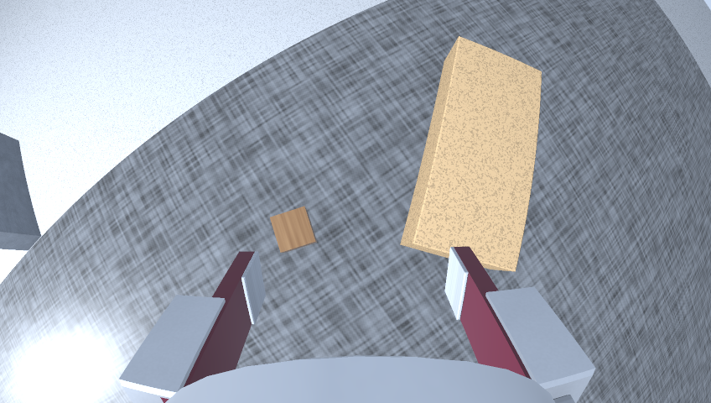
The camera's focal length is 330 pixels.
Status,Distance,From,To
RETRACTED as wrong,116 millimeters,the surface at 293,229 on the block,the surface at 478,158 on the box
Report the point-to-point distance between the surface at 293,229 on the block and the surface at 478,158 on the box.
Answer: 128 millimeters
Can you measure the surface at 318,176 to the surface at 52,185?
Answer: 1507 millimeters
